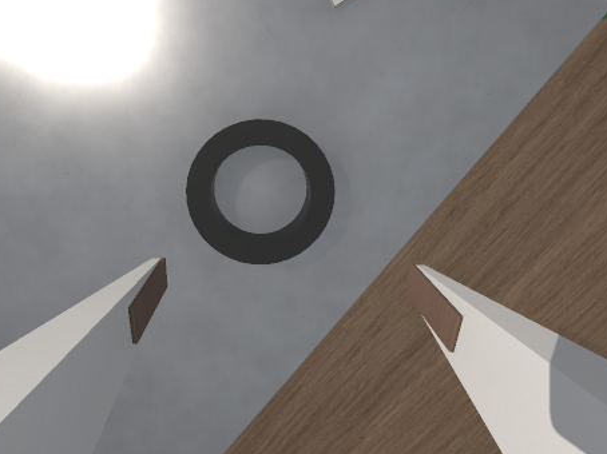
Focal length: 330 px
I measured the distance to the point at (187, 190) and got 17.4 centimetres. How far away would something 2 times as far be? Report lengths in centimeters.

34.8 centimetres

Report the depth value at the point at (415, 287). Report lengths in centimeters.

Approx. 9.2 centimetres

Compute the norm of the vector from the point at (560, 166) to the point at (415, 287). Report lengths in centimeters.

Approx. 92.2 centimetres

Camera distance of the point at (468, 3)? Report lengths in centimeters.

Approx. 18.2 centimetres

